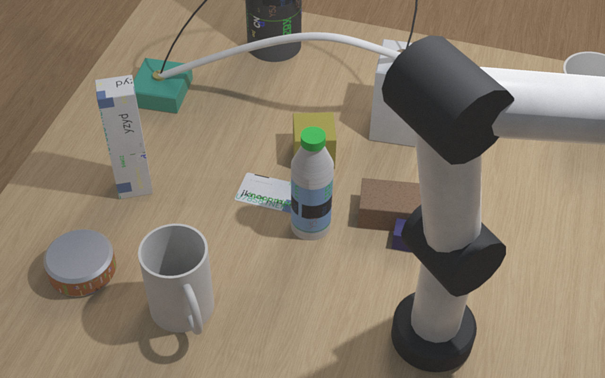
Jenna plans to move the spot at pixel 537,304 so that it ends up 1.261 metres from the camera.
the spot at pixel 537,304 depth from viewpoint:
1.043 metres
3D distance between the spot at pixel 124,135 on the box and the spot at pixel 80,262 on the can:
0.168 metres
